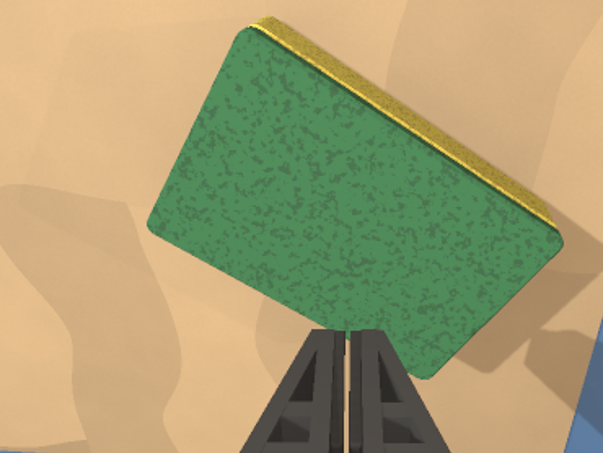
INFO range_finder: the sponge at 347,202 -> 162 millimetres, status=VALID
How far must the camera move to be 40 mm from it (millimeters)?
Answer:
122 mm
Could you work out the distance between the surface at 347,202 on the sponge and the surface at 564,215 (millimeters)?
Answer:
81 mm
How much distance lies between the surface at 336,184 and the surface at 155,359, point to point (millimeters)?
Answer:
136 mm
